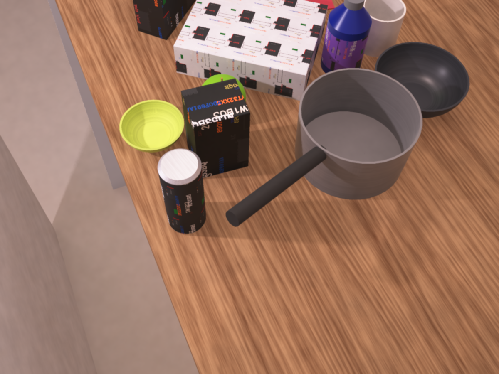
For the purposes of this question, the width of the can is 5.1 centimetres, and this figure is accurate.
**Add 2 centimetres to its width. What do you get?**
7.1 centimetres

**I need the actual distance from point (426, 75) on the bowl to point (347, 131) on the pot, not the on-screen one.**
18 centimetres

